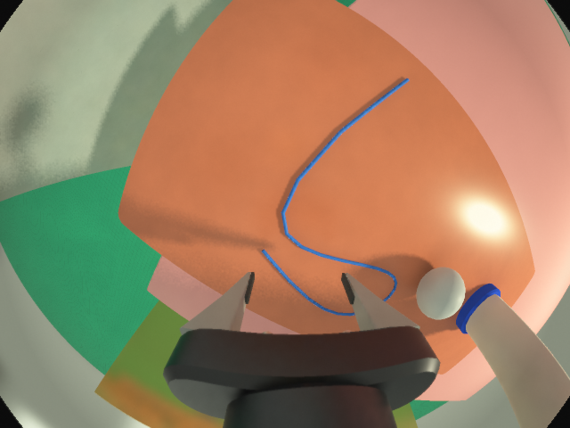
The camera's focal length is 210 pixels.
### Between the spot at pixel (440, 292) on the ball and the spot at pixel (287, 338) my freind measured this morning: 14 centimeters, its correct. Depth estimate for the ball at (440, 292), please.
12.5 centimeters

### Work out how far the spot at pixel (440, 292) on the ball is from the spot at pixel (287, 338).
14 centimeters

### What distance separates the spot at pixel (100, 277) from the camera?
91.6 centimeters

